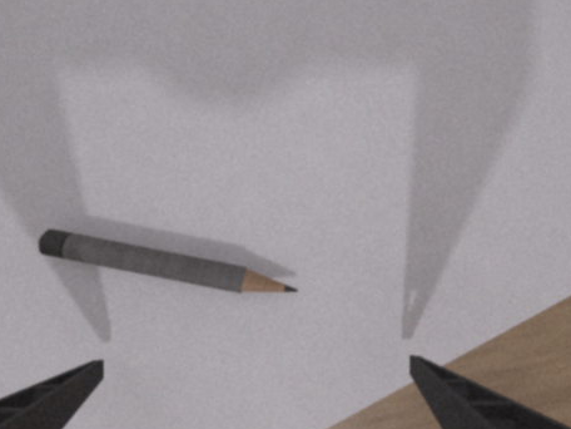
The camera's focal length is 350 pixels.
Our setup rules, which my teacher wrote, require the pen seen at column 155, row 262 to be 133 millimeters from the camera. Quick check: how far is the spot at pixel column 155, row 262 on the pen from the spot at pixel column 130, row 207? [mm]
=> 25 millimeters
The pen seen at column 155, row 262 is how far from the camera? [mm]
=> 123 millimeters
